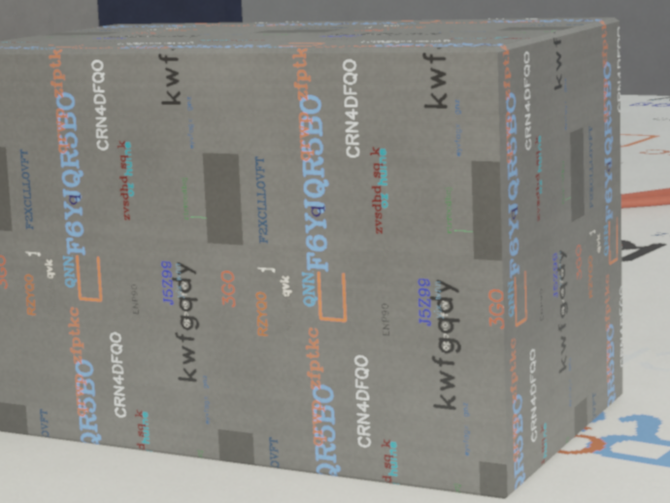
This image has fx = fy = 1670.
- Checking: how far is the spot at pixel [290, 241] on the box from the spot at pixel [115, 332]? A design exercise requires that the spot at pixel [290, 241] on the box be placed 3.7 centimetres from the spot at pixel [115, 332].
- 4.4 centimetres.
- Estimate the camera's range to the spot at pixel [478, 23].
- 33 centimetres.
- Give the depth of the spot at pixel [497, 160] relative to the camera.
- 27.7 centimetres.
